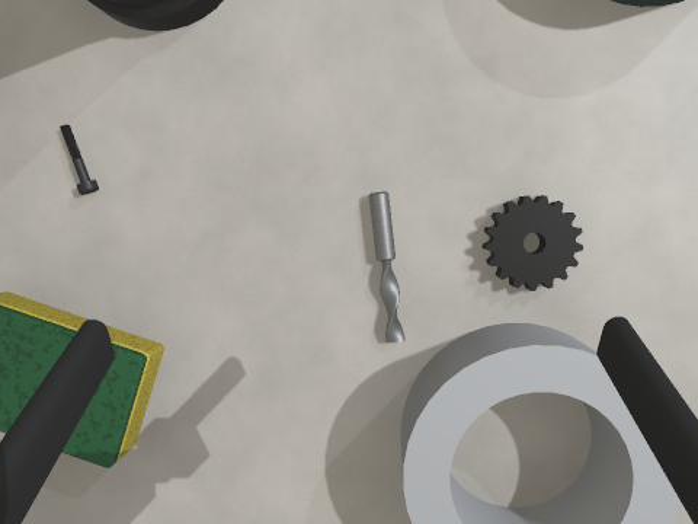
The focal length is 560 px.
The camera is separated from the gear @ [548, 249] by 26cm.
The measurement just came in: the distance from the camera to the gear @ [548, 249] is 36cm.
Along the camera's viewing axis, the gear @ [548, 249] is 36cm out.
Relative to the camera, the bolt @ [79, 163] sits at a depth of 38cm.
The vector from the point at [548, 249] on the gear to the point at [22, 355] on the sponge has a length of 35cm.
